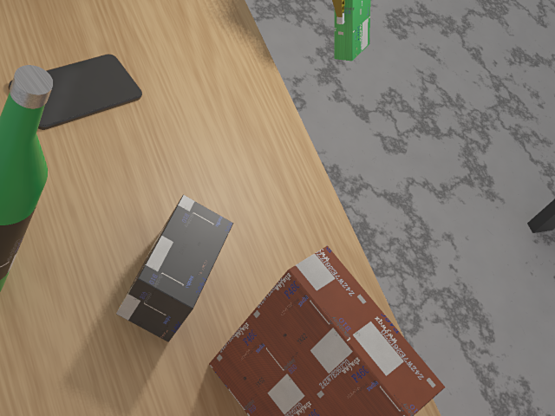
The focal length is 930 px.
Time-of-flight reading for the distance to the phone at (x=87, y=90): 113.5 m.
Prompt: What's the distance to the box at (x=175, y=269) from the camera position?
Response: Its depth is about 95.5 centimeters.

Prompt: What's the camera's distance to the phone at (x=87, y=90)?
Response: 113.5 m can't be right. It looks like about 113.5 centimeters.

